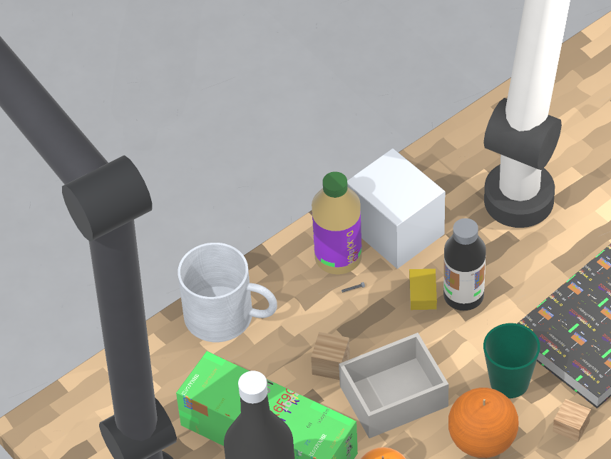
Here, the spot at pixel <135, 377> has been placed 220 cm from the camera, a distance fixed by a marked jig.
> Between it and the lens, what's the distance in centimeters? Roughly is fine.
220 cm
